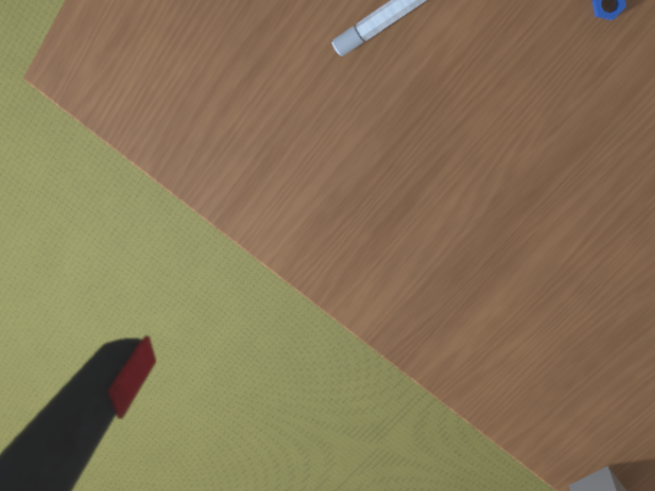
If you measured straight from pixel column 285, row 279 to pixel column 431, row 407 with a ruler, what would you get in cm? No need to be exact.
82 centimetres
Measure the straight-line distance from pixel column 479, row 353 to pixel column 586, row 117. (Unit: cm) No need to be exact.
14 centimetres
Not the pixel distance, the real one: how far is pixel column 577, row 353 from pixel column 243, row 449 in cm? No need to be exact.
101 centimetres
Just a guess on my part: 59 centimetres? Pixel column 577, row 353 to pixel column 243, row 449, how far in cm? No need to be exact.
101 centimetres
